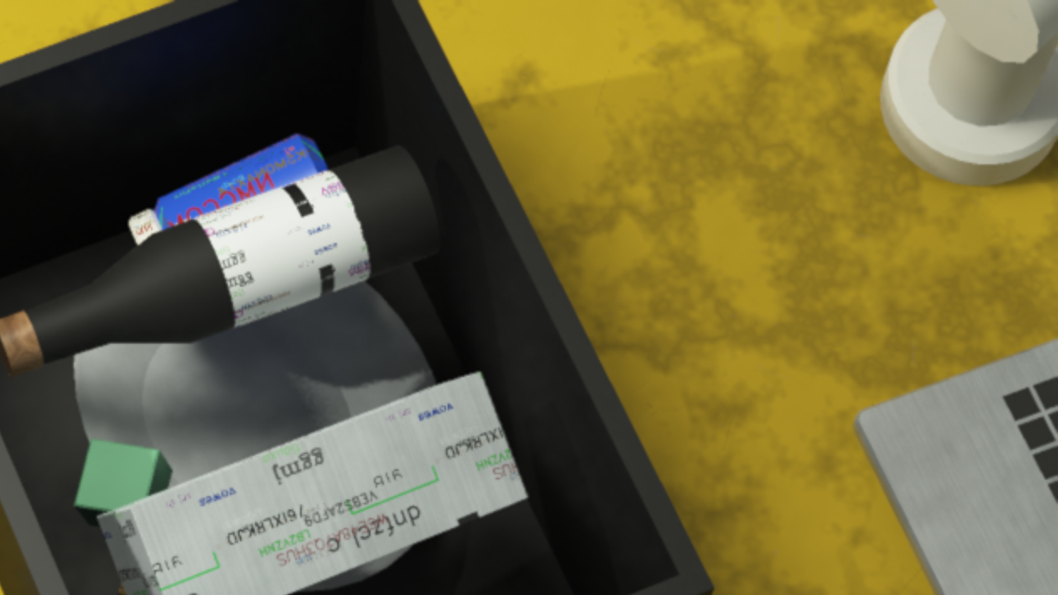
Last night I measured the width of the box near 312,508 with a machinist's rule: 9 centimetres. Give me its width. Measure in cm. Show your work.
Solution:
Real size = 9.0 cm (your figure)
There's nothing to calculate: the width is 9.0 cm.
